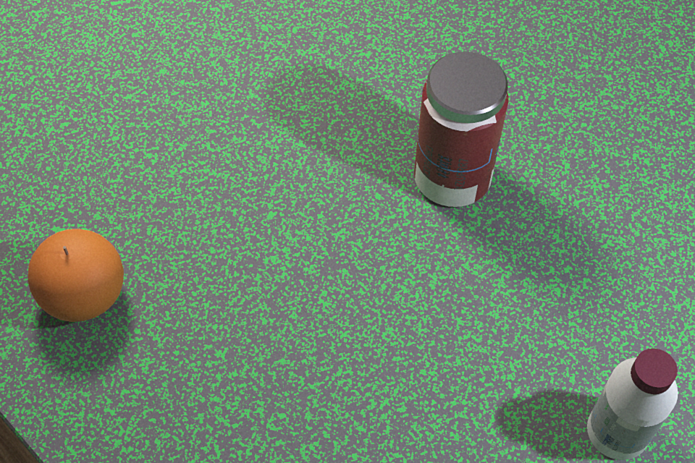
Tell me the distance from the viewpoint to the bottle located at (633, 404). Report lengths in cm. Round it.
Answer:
Its depth is about 80 cm.
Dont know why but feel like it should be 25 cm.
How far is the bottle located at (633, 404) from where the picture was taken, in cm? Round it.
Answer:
Close to 80 cm.
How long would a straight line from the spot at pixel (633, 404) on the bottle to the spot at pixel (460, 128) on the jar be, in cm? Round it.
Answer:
~26 cm
